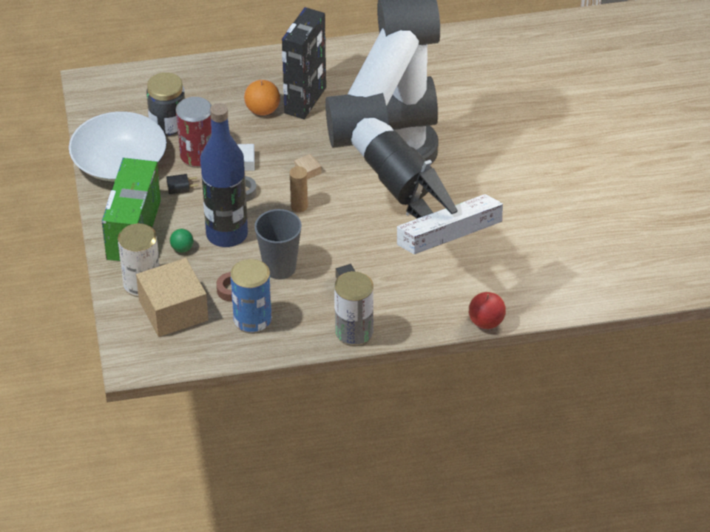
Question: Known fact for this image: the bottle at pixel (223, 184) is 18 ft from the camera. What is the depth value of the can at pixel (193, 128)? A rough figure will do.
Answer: 19 ft.

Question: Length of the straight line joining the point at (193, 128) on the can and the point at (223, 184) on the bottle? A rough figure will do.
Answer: 1 ft.

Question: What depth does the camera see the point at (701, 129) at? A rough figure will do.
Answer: 19 ft.

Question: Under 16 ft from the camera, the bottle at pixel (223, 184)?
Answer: No.

